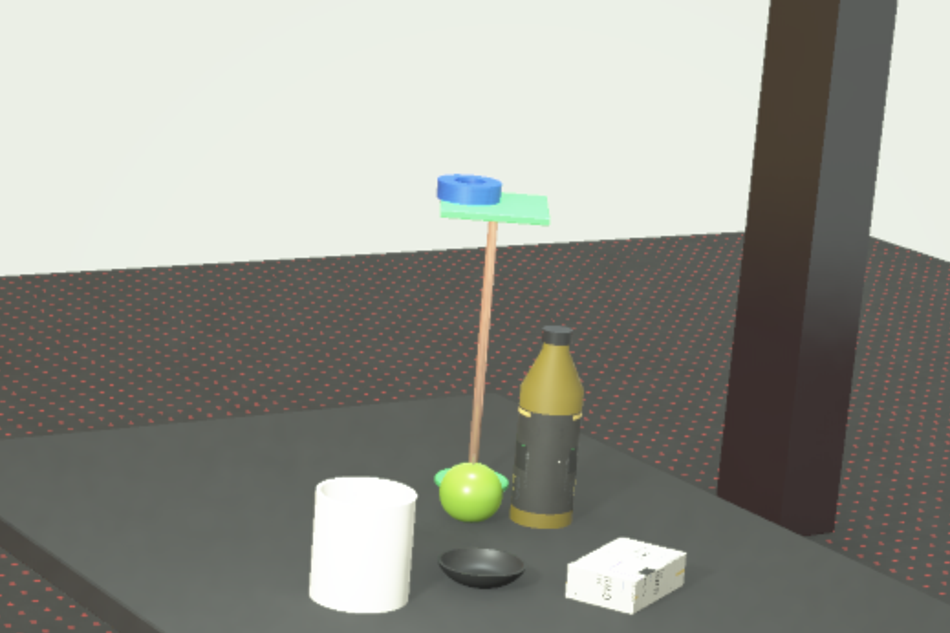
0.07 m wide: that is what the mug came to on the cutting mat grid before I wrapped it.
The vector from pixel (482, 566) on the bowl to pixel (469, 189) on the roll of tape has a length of 0.32 m.
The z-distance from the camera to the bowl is 2.13 m.
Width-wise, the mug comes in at 0.07 m.
